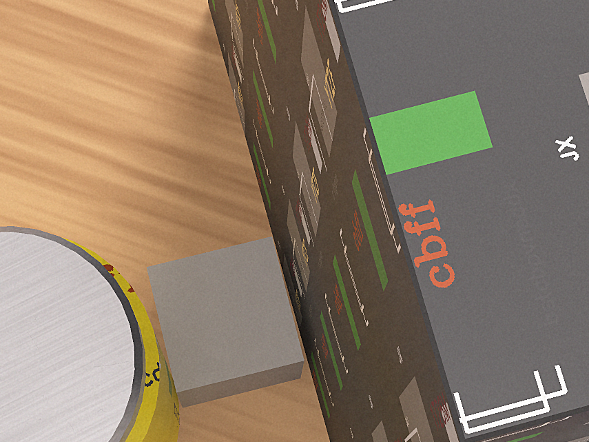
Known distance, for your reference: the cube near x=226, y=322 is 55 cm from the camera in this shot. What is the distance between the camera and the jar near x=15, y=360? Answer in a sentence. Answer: Measured from the camera, the jar near x=15, y=360 is 43.8 cm away.
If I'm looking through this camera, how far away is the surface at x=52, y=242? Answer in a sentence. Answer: The surface at x=52, y=242 sits 44.6 cm from the camera.
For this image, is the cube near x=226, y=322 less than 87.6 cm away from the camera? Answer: yes
